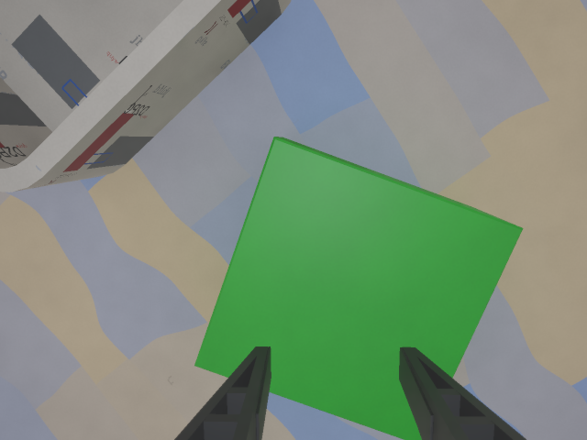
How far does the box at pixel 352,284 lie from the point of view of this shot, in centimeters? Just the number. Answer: 16.4
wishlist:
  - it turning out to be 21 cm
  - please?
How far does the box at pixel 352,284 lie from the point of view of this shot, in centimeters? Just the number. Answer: 16.4
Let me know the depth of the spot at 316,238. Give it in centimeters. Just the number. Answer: 16.1
